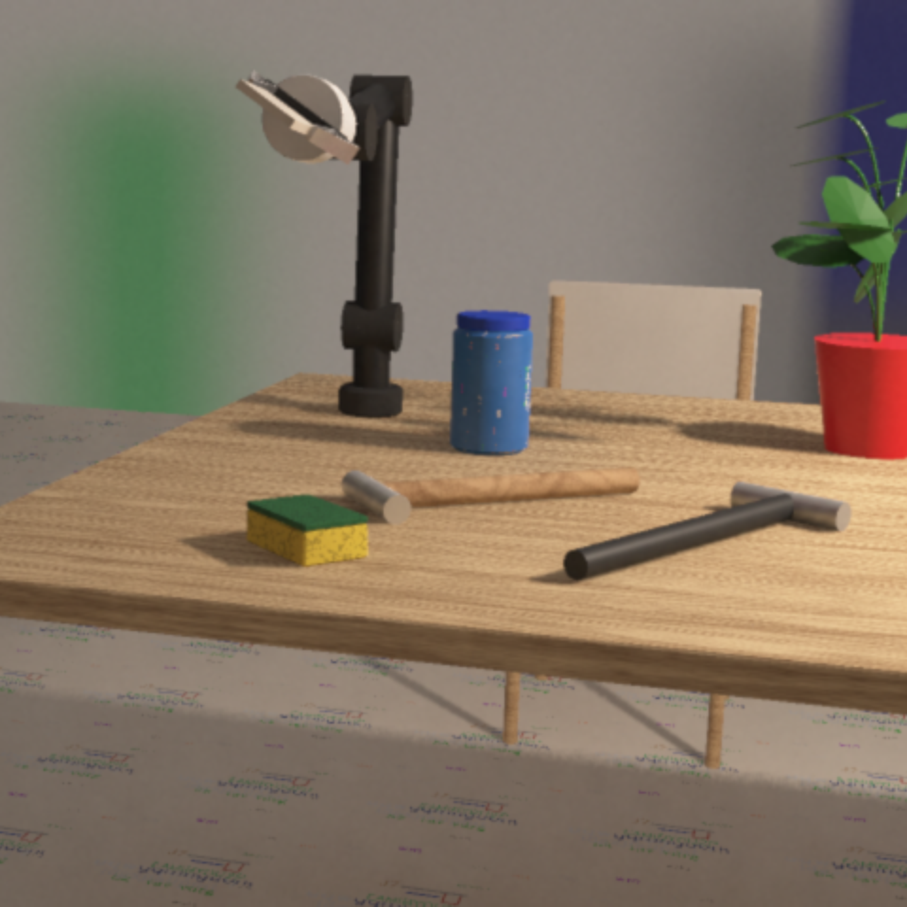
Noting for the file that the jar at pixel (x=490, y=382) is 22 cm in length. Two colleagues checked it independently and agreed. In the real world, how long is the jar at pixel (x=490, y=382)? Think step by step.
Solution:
Physical size ≈ 22.0 cm (as stated)
Answer: 22.0 cm
